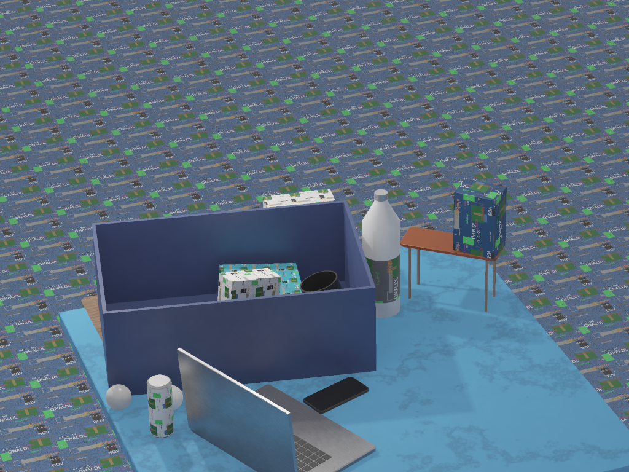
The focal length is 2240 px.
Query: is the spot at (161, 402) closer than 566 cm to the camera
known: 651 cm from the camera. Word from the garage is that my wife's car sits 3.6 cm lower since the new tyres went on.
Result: no
